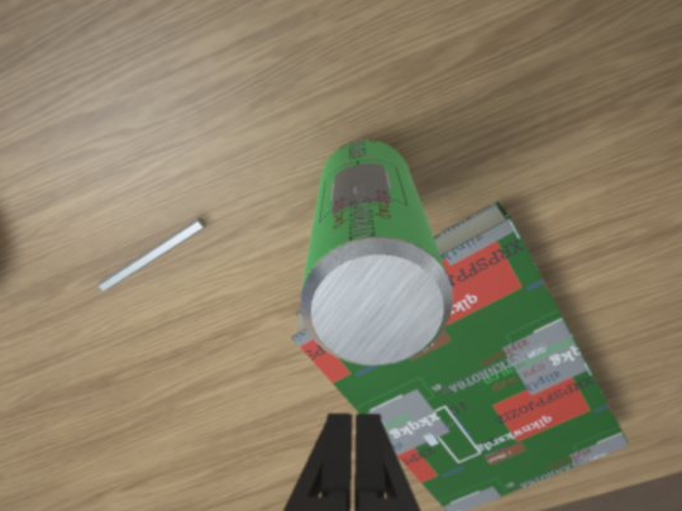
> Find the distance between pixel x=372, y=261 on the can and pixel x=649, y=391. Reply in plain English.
roughly 0.325 meters
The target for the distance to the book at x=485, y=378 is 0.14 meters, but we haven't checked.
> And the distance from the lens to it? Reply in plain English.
About 0.312 meters.
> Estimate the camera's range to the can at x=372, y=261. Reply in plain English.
0.148 meters from the camera.
